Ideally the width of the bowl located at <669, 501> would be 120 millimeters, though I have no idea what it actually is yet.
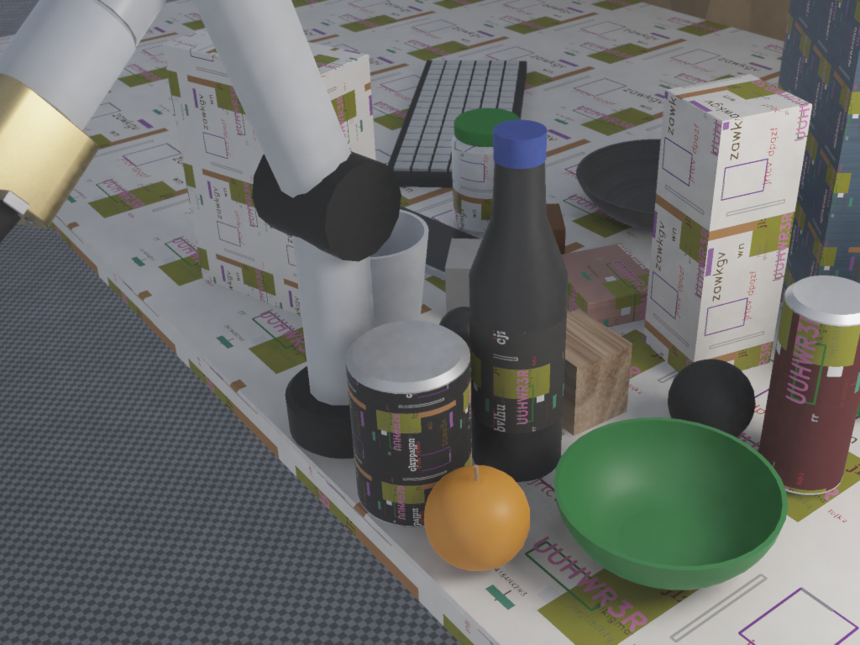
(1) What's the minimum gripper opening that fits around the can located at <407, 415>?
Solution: 72 millimeters.
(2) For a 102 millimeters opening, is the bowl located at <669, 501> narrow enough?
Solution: No.
